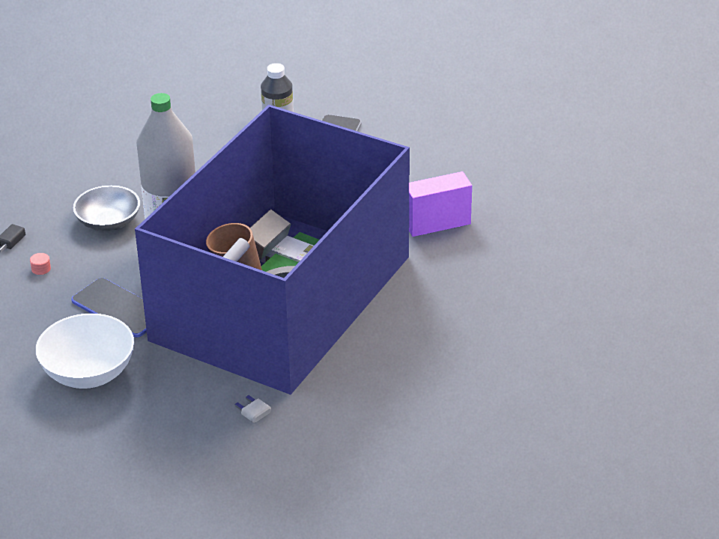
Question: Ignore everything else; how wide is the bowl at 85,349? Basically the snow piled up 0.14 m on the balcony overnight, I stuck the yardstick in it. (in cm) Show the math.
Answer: Depth ≈ 265.6 cm
Endpoints: (36, 351), (132, 351)
Span in pixels = 132 - 36 = 96 px
Focal length ≈ 1750 px
Actual span = depth × span in pixels / focal length = 265.6 × 96 / 1750 = 14.6 cm
